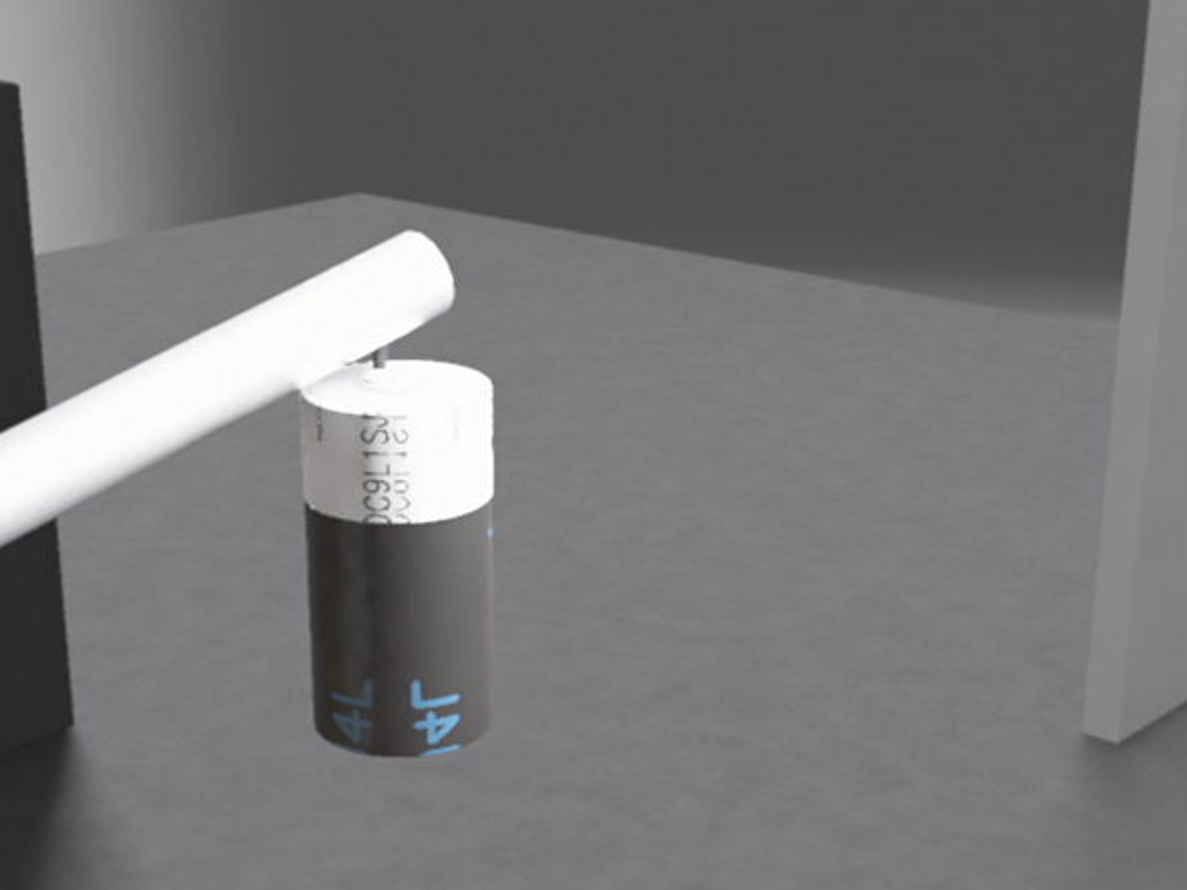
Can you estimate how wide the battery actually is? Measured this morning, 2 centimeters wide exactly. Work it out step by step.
True size ≈ 2.0 cm (from the question)
There's nothing to calculate: the width is 2.0 cm.
